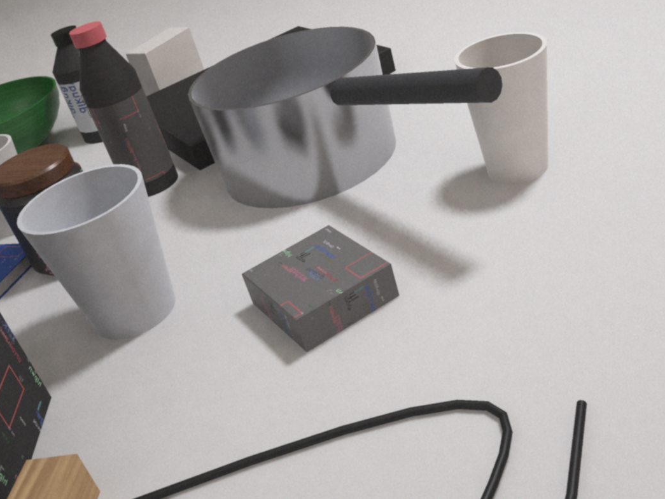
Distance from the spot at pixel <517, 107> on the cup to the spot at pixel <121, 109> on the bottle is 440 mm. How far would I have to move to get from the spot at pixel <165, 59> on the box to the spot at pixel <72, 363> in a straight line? 621 mm
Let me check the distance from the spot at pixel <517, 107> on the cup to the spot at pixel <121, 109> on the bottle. 440 mm
